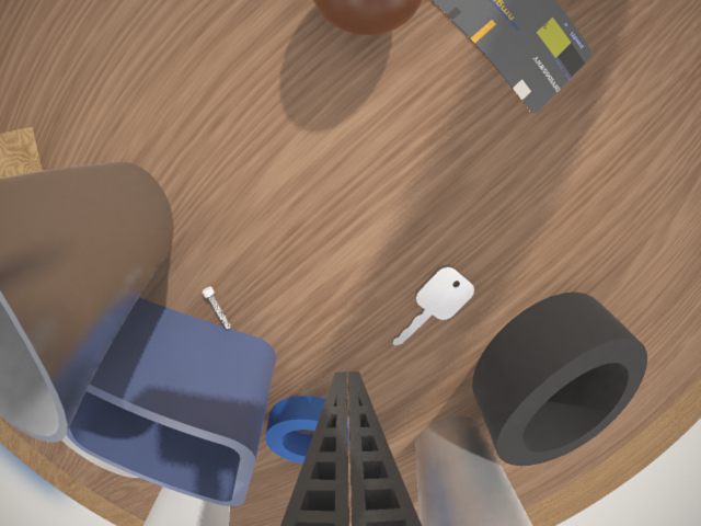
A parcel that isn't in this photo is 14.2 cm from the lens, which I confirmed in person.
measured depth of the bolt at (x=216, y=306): 15.8 cm.
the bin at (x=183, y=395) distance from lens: 12 cm.
